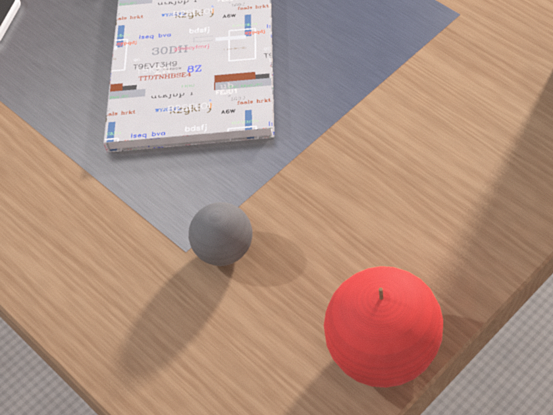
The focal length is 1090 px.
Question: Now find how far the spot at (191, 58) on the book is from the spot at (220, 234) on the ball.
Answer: ~0.191 m.

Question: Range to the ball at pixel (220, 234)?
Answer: ~0.715 m.

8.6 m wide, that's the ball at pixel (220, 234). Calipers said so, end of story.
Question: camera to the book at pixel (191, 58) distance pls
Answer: ~0.854 m.

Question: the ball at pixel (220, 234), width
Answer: About 0.042 m, going by the photo. Is 8.6 m a typo?

